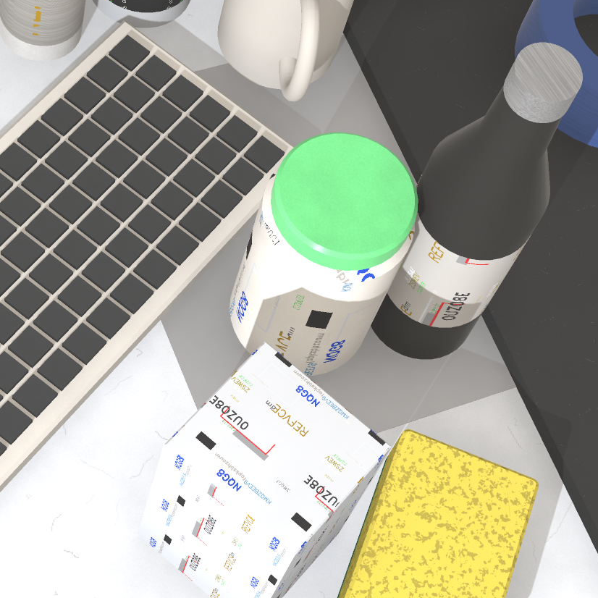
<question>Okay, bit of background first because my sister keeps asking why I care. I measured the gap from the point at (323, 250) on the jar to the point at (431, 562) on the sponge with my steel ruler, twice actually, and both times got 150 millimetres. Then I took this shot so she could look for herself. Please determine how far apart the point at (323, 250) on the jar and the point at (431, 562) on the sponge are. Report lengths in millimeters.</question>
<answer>150 millimetres</answer>
